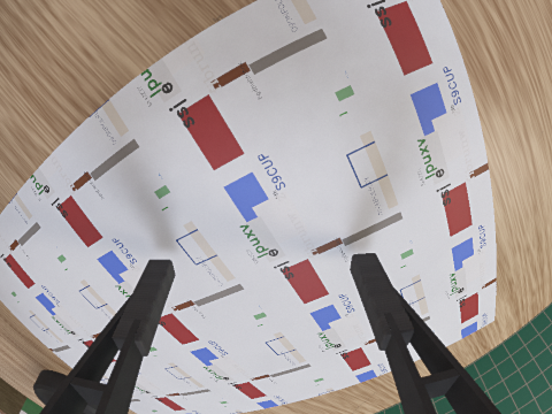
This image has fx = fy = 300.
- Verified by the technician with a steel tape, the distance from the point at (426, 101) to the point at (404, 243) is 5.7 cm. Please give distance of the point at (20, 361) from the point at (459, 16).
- roughly 38 cm
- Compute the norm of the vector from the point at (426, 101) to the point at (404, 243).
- 5.7 cm
